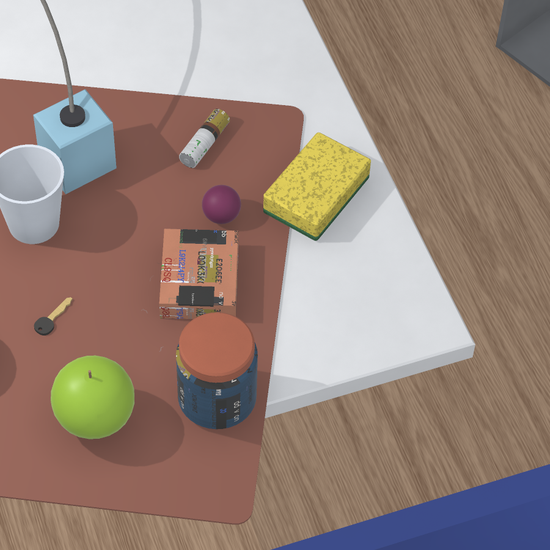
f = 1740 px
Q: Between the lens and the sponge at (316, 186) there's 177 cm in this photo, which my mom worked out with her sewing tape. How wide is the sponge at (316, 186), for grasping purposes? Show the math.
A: Distance from the camera = 177.0 cm (given)
Edges: (290, 164), (343, 207)
Size in the image = √((343 − 290)² + (207 − 164)²) = 68 px
Actual size = distance from the camera × size in the image / focal length = 177.0 × 68 / 1740 = 6.9 cm
